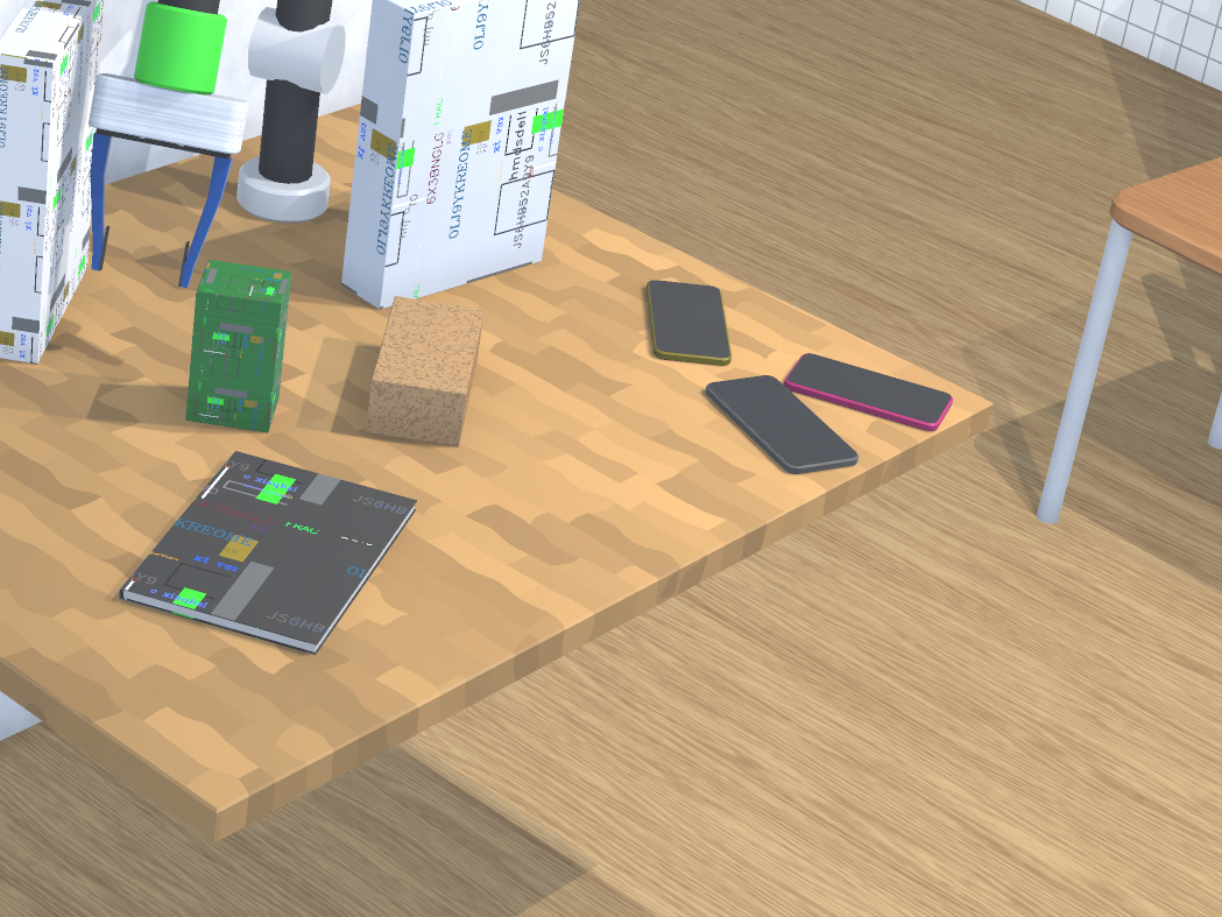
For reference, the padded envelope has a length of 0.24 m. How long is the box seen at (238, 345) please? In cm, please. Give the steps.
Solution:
Distance from the camera: about 246.8 cm
Edge pixels: (229, 426), (245, 264)
Size in pixels = sqrt((245 - 229)^2 + (426 - 264)^2) = 163 px
Focal length: about 2920 px
Actual size = distance from the camera * size in pixels / focal length = 246.8 * 163 / 2920 = 13.8 cm
